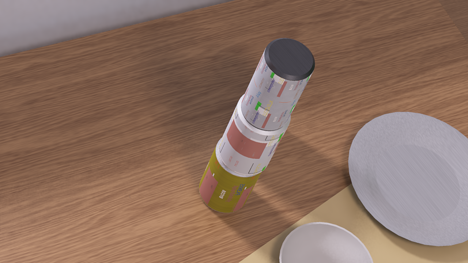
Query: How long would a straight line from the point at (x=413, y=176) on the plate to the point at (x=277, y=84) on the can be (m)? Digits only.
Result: 0.46
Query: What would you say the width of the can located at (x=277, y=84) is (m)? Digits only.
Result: 0.06
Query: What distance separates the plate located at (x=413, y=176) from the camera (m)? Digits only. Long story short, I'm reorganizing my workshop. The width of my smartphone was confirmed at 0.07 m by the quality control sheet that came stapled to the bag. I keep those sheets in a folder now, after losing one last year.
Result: 1.87
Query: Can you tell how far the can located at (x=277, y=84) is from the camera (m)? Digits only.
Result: 1.49
